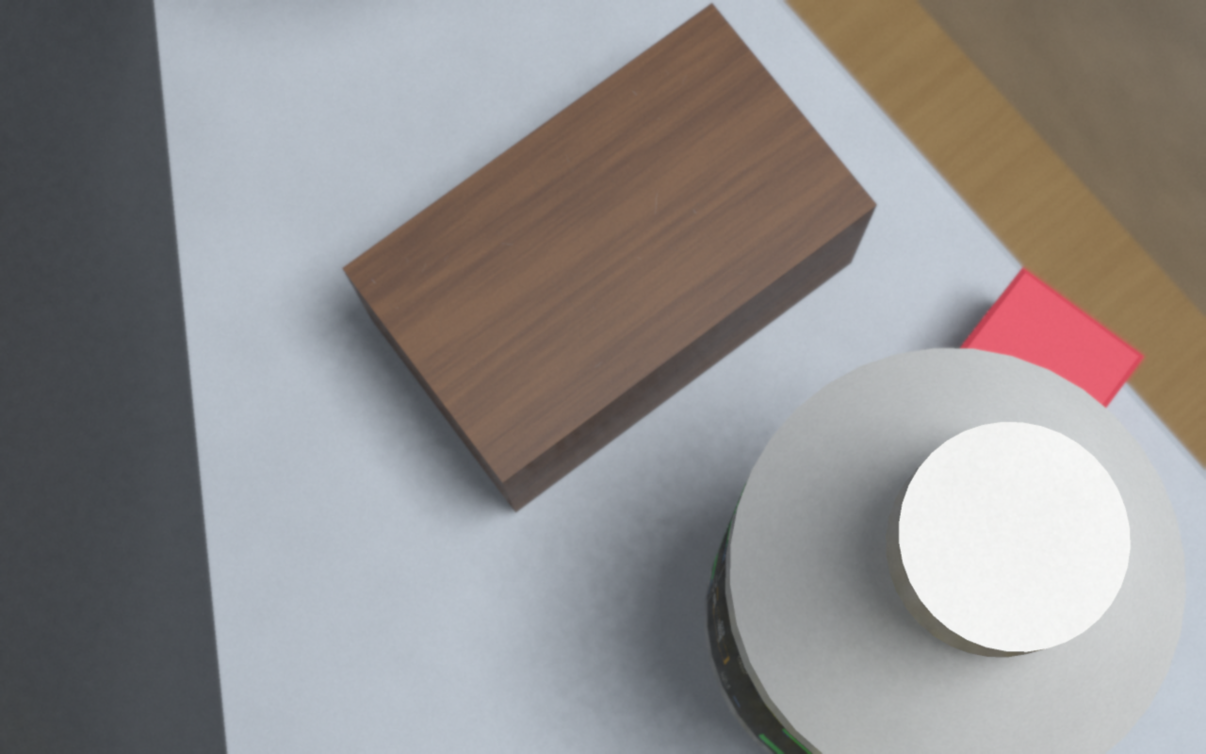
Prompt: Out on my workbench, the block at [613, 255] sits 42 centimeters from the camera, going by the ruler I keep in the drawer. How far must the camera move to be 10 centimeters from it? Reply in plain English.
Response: Going by the figure you gave, it's 32 centimeters.

